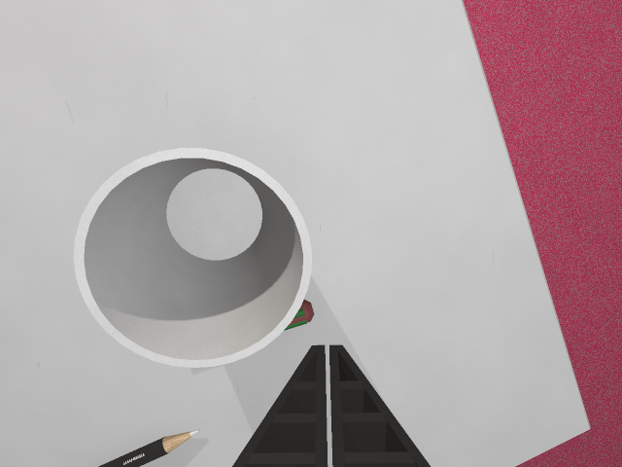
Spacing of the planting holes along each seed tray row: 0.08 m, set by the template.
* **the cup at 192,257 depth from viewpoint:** 0.21 m
